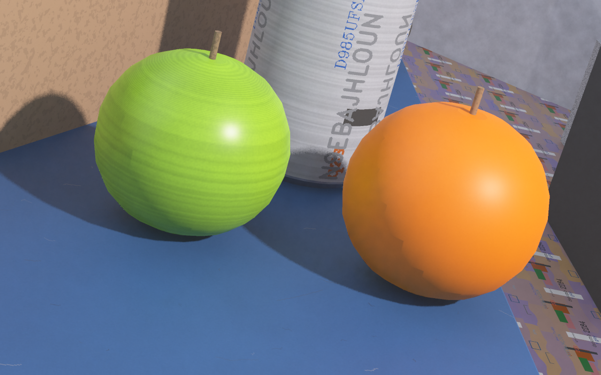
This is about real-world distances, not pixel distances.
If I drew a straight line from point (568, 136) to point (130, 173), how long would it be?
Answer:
The distance is about 2745 mm.
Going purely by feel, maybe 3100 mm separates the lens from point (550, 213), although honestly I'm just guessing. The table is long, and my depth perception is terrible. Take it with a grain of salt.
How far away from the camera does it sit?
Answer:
About 3052 mm from the camera.
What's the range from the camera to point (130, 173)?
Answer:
Roughly 397 mm from the viewpoint.
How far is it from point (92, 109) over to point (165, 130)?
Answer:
The distance is about 122 mm.
